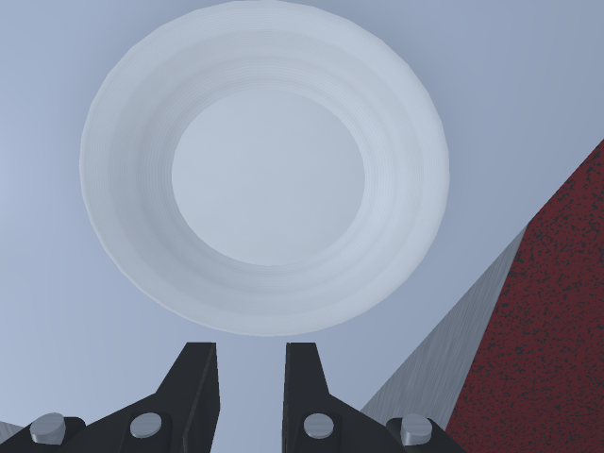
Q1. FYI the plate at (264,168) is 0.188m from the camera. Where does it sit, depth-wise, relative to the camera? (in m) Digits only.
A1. 0.188

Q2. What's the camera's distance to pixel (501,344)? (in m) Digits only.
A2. 1.117

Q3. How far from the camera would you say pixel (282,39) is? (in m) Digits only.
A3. 0.154

